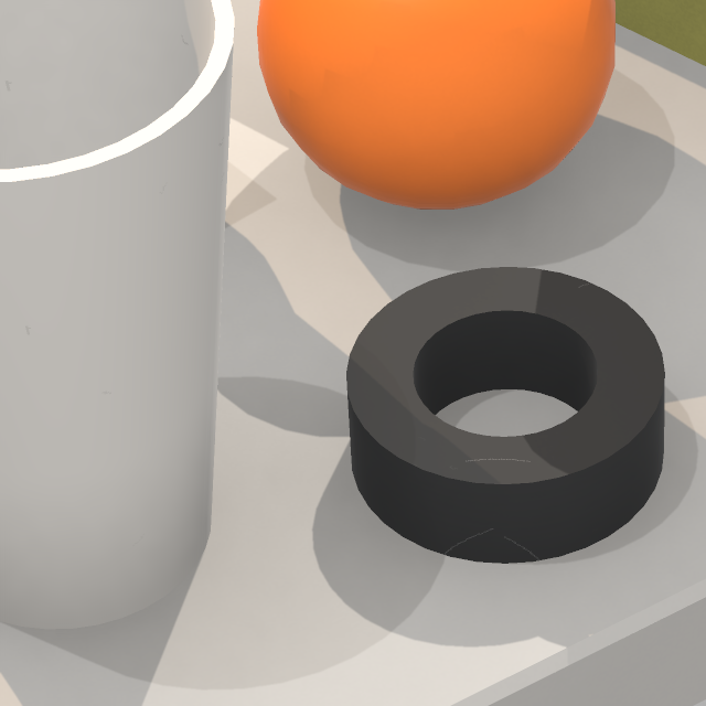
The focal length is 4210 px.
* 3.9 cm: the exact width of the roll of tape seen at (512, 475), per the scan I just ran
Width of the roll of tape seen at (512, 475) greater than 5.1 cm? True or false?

false

